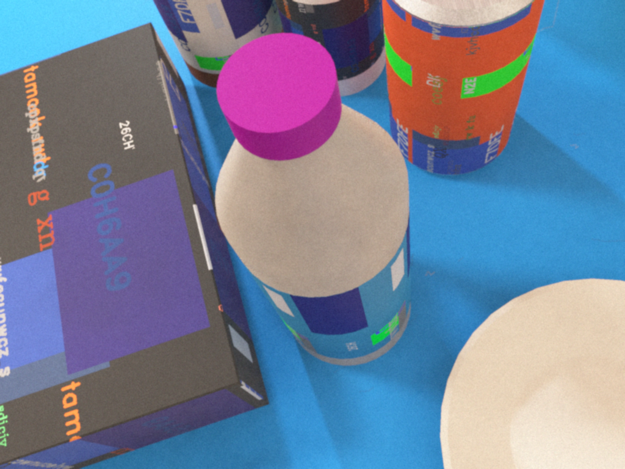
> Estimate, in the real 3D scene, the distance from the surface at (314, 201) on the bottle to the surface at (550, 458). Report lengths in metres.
roughly 0.178 metres
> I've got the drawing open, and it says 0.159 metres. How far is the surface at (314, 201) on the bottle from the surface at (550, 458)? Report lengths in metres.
I get 0.159 metres.
